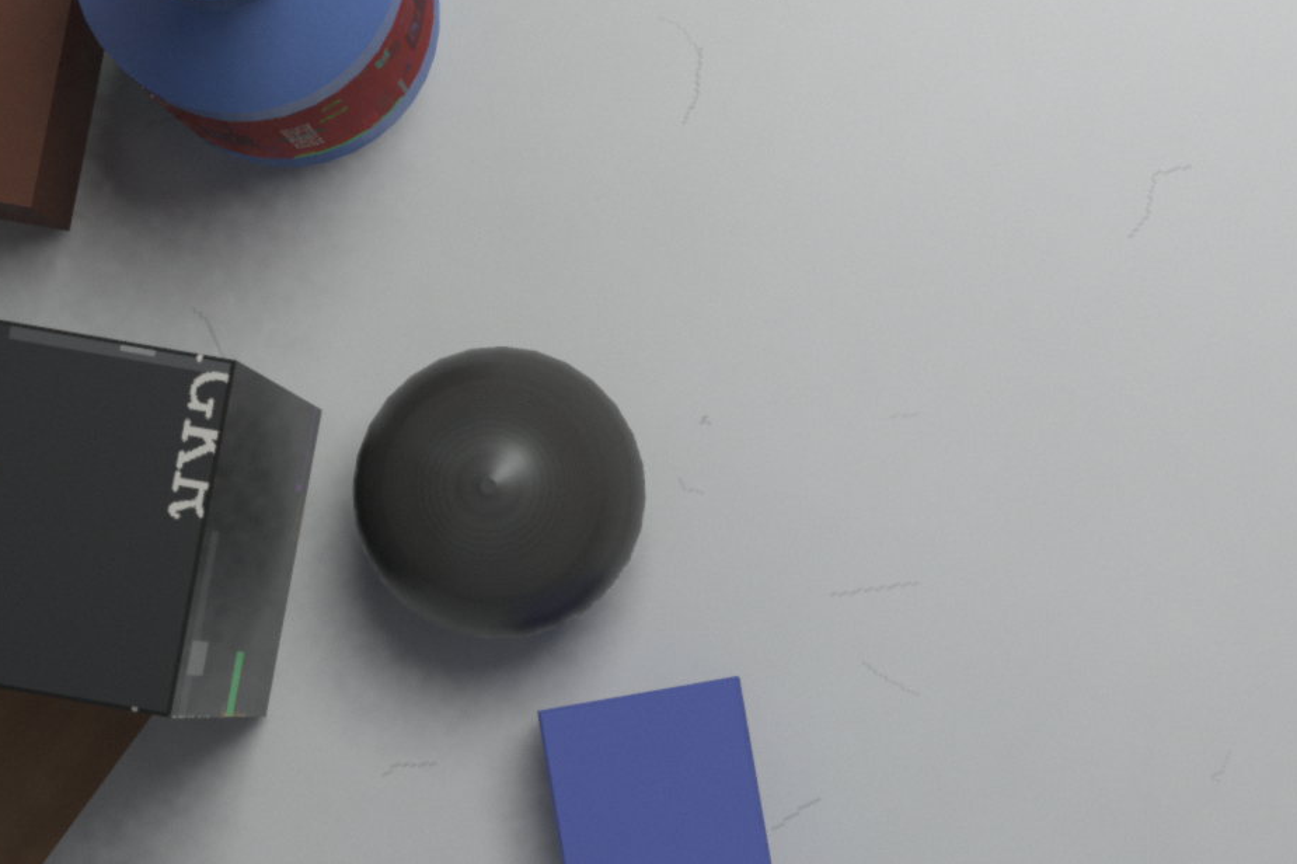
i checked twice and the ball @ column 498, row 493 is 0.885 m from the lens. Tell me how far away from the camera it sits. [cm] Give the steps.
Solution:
Distance ≈ 88.5 cm (as stated)
There's nothing to calculate: the depth is 88.5 cm.
